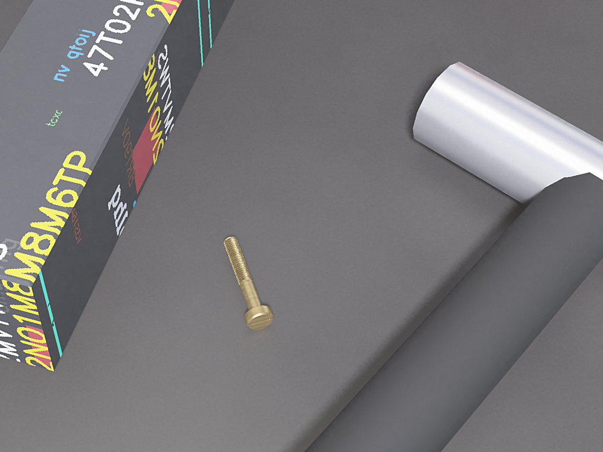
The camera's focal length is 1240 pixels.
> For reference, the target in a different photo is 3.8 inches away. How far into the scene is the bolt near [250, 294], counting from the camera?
13.3 inches.
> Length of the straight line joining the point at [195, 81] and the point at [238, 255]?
2.9 inches.
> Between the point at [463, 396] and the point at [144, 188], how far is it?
4.7 inches.
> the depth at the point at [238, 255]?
13.6 inches.
